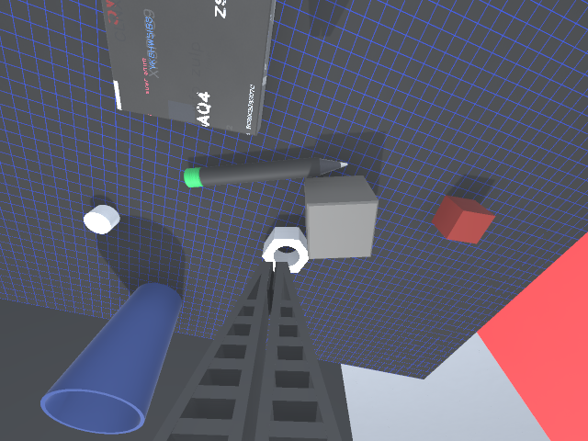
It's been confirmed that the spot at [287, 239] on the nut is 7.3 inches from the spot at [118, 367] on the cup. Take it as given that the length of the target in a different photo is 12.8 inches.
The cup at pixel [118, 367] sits 8.9 inches from the camera.
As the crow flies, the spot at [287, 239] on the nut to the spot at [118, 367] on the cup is 7.3 inches.
